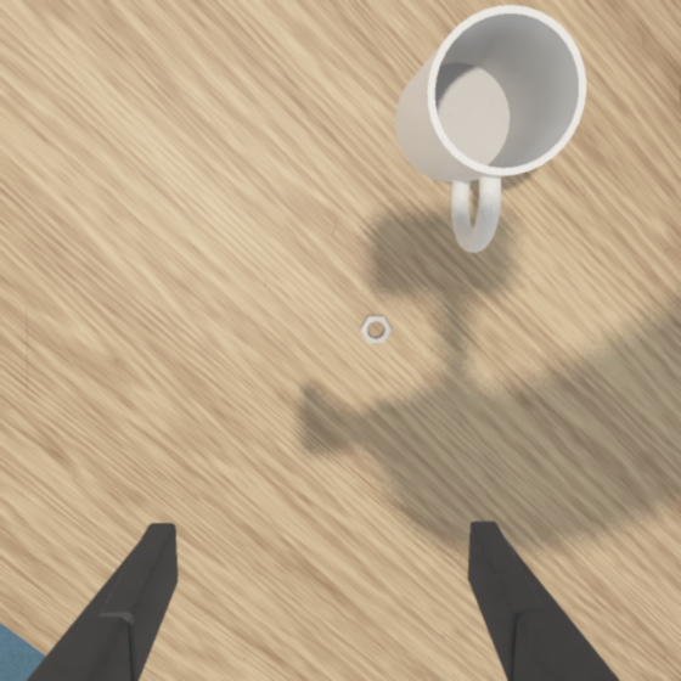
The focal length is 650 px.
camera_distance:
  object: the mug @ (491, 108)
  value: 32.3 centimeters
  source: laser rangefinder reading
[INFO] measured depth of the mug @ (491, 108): 32.3 centimeters.
